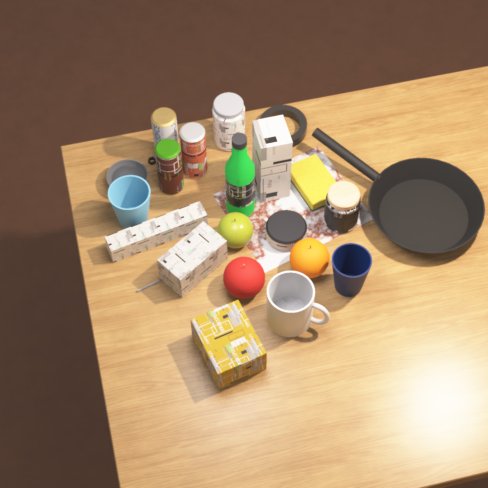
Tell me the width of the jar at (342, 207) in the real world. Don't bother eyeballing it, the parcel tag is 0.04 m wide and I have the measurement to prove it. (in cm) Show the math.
Distance from the camera ≈ 208.8 cm
Edge pixels: (325, 205), (359, 208)
Span in the image = sqrt((359 - 325)^2 + (208 - 205)^2) = 34 px
Focal length ≈ 1030 px
Actual span = distance from the camera * span in the image / focal length = 208.8 * 34 / 1030 = 6.9 cm
